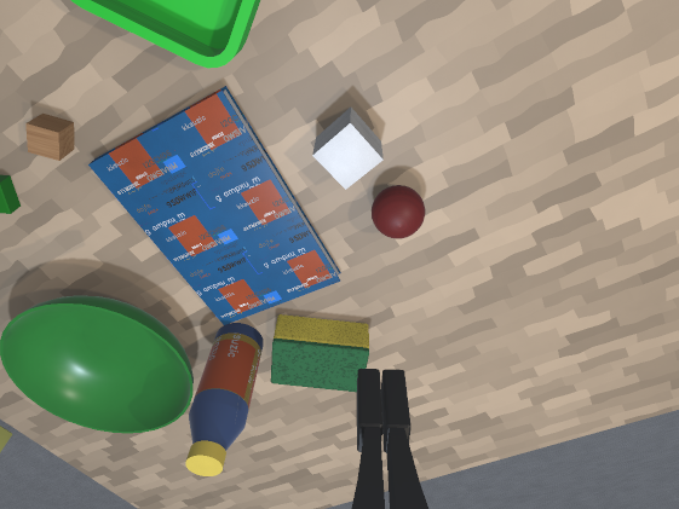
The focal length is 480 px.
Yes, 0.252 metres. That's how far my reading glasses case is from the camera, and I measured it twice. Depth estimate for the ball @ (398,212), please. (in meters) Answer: About 0.361 metres
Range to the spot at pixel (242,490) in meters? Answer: About 0.664 metres
